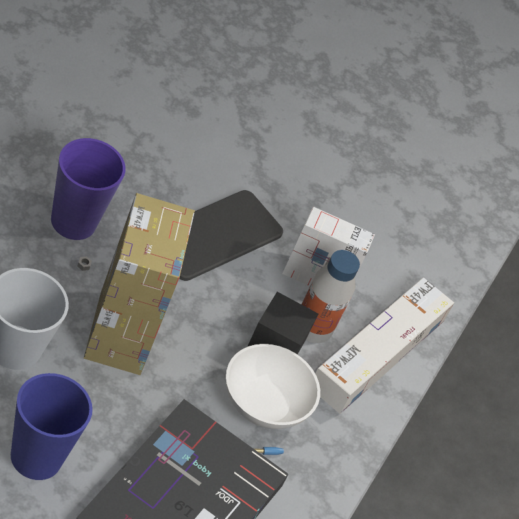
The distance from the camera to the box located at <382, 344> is 2.17 m.
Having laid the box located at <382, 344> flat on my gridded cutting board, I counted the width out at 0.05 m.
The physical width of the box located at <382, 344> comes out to 0.05 m.
